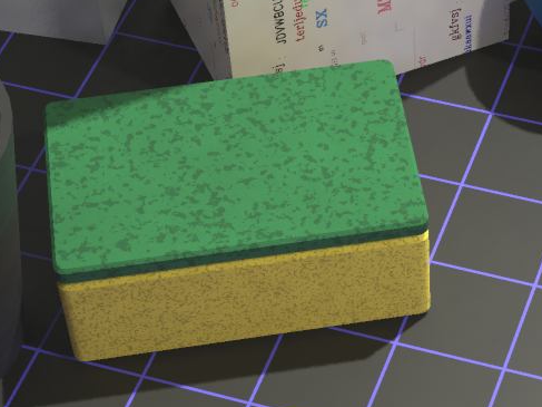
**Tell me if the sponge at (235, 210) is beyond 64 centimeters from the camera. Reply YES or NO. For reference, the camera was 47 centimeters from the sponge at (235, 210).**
NO

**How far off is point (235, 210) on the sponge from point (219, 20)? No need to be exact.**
7 centimeters

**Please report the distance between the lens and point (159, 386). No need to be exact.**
48 centimeters

